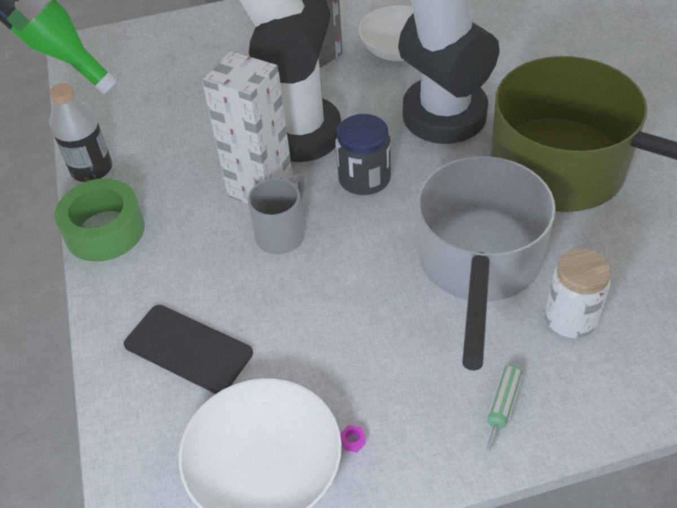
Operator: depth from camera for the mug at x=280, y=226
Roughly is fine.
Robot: 1.09 meters
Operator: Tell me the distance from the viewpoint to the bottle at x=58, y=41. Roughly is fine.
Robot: 1.18 meters
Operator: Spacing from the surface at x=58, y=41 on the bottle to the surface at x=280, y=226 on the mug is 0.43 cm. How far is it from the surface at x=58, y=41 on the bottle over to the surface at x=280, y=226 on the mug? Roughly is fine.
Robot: It looks closer to 0.43 meters, so I'd double-check that 0.43 cm.
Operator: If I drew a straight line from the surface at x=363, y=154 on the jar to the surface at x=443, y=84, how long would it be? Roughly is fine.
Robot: 0.16 meters
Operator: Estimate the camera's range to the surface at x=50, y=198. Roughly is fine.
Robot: 2.08 meters
